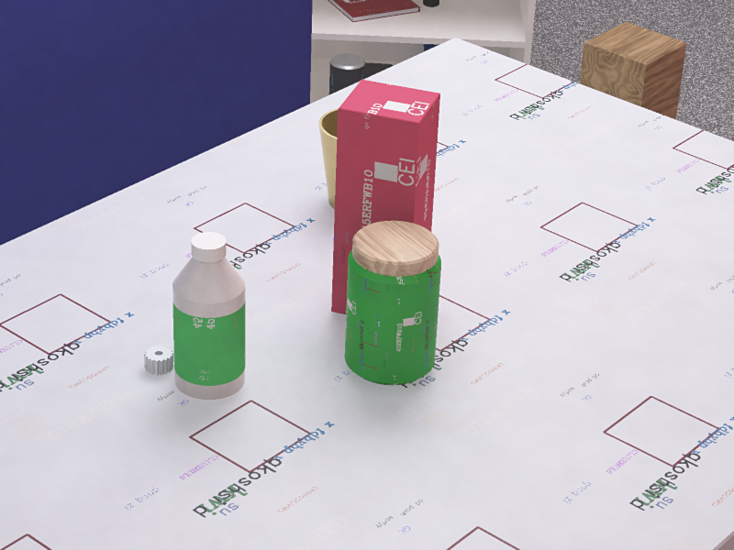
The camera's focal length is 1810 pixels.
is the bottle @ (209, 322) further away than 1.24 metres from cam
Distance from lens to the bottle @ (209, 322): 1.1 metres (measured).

No

